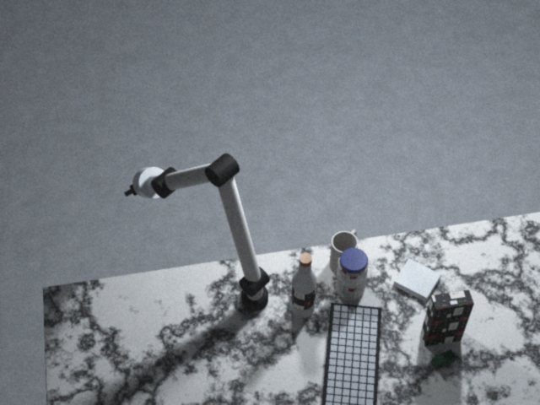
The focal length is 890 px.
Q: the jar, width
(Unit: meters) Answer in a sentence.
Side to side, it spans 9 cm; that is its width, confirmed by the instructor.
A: The stated value is 0.09 m.
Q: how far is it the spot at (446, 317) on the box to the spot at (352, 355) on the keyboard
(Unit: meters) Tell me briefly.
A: Straight line: 0.3 m.
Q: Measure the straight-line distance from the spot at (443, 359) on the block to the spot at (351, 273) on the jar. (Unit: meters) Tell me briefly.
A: 0.36 m
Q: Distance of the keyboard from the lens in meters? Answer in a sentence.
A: That's 2.63 m.
